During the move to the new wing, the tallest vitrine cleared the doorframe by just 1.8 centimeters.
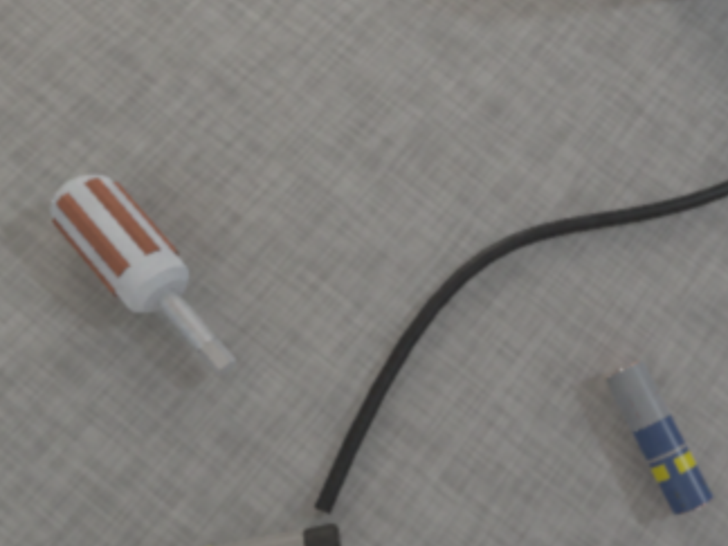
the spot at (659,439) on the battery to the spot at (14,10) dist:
27.9 centimeters.
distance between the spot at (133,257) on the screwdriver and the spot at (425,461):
11.3 centimeters.
